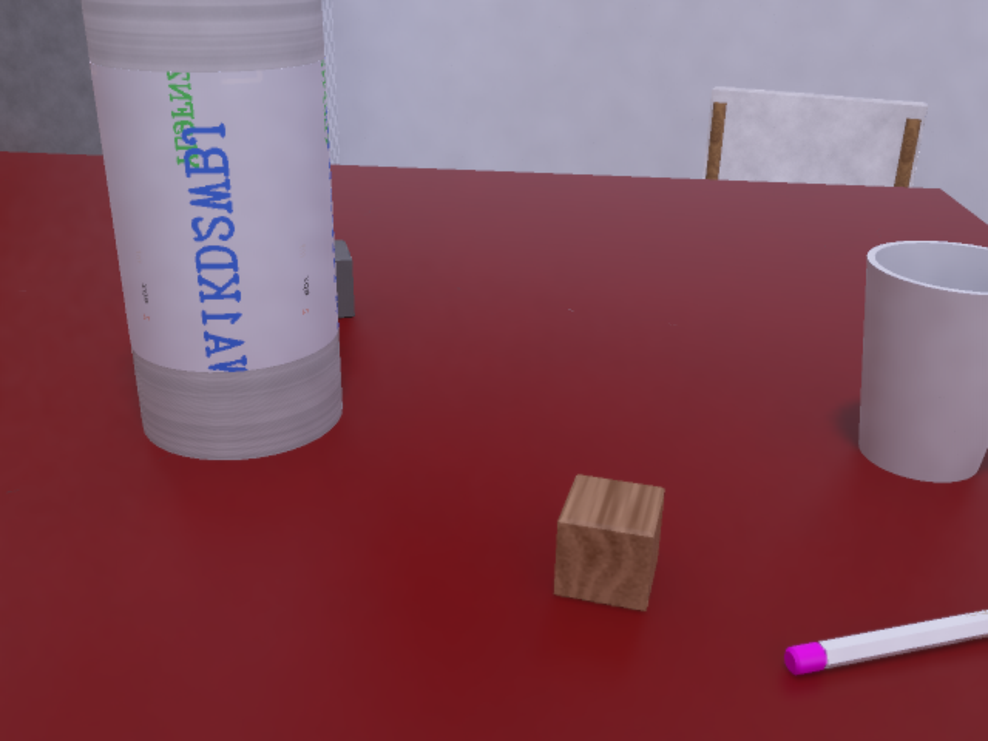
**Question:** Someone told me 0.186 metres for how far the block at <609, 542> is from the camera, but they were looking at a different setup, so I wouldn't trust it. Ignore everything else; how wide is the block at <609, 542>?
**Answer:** Roughly 0.032 metres.

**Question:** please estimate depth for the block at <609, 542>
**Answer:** Roughly 0.312 metres from the viewpoint.

